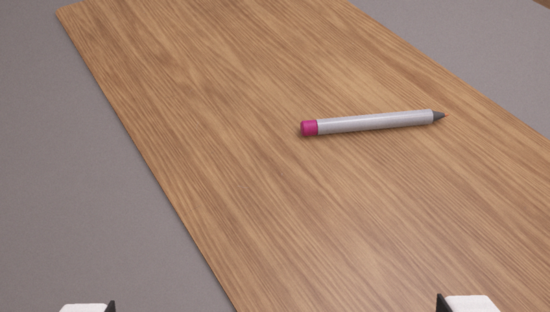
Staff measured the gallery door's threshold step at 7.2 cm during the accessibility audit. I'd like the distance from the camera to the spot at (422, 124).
Roughly 32 cm.
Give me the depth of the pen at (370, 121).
Roughly 31.2 cm.
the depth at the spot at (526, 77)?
Roughly 36.5 cm.
